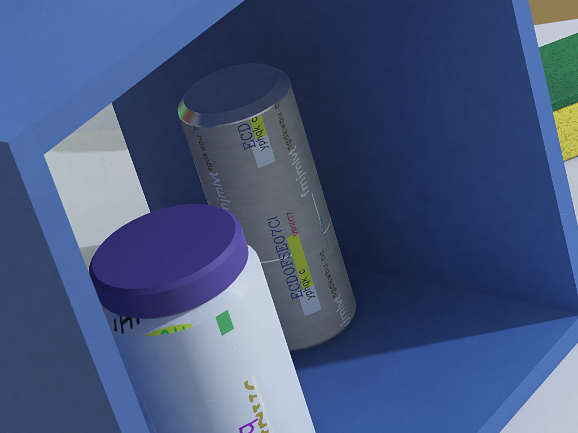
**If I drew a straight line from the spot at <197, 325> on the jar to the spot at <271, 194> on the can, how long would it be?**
115 mm

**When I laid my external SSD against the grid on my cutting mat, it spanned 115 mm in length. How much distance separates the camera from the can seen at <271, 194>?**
850 mm

